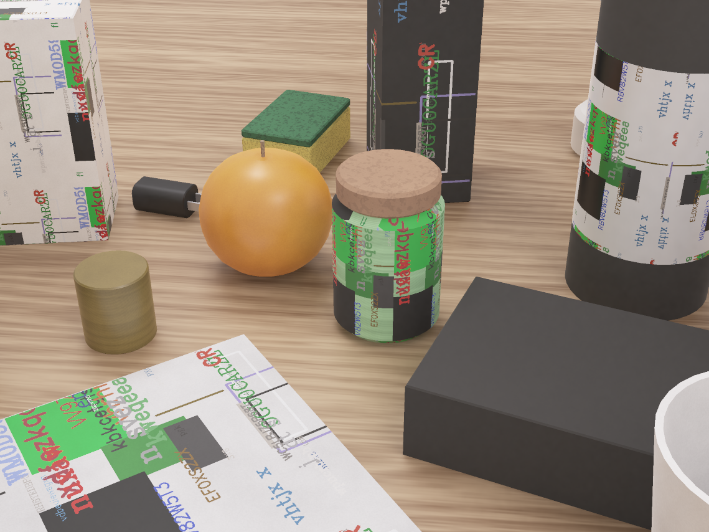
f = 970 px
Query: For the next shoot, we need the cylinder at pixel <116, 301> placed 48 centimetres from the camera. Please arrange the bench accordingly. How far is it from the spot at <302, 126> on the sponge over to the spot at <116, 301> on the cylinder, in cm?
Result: 25
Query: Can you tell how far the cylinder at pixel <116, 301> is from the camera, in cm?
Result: 53
